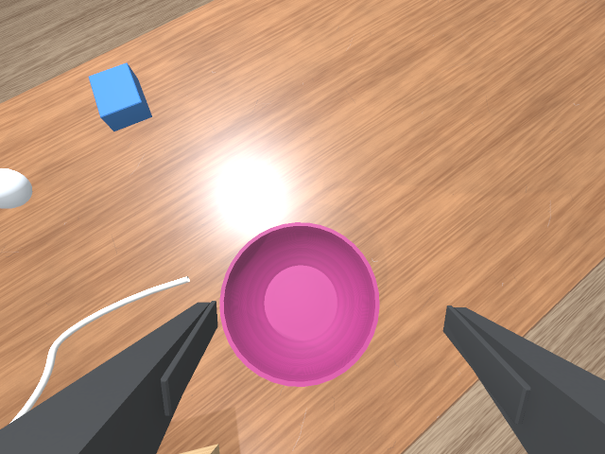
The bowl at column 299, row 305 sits 9.2 in from the camera.
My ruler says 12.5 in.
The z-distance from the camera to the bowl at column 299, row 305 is 12.5 in.
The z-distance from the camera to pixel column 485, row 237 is 13.5 in.
